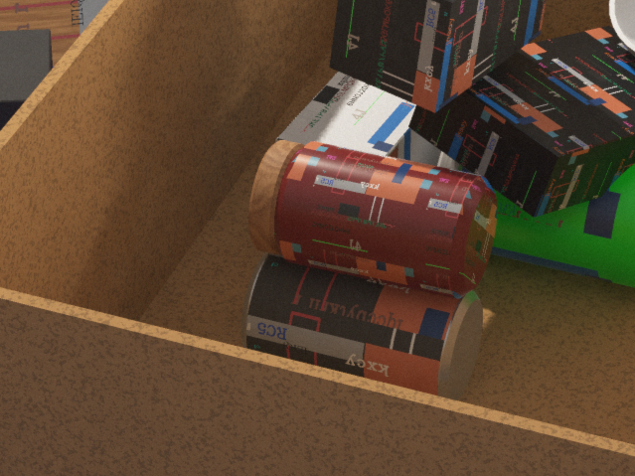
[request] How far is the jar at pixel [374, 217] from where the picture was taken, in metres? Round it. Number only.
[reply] 1.5
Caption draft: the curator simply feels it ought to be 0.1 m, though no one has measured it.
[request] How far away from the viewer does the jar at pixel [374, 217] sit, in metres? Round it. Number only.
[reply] 1.5
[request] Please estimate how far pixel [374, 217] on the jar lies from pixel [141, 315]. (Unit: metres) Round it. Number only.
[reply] 0.2
